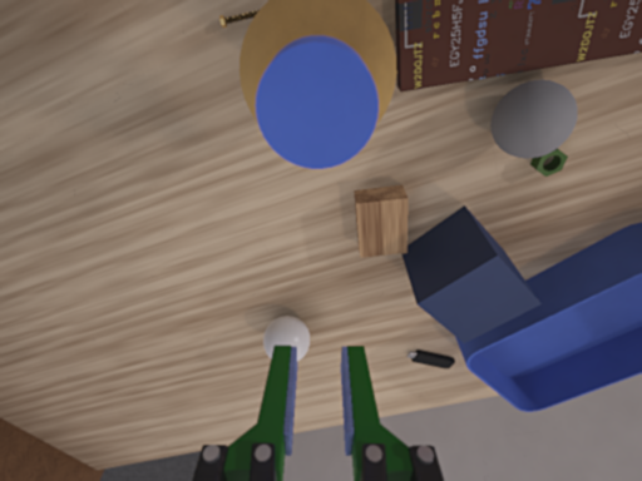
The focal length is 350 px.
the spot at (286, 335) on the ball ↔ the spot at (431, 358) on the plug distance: 15.1 centimetres.
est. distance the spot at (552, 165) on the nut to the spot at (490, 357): 20.3 centimetres.
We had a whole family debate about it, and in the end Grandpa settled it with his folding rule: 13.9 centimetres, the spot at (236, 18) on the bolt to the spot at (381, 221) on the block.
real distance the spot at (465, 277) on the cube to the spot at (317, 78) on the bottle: 16.4 centimetres.
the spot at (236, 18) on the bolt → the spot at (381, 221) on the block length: 13.9 centimetres.
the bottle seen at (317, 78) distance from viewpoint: 8 centimetres.
